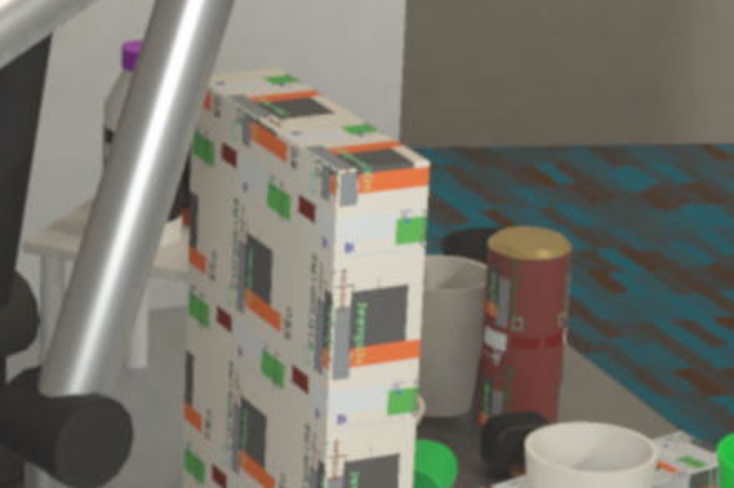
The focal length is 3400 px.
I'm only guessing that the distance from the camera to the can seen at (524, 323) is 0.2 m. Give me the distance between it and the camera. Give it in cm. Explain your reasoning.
Physical size ≈ 5.1 cm
Opposite edges: (484, 326), (564, 331)
Apparent size = √((564 - 484)² + (331 - 326)²) = 80 px
Depth = focal length · physical size / apparent size = 3400 · 5.1 / 80 = 216.8 cm
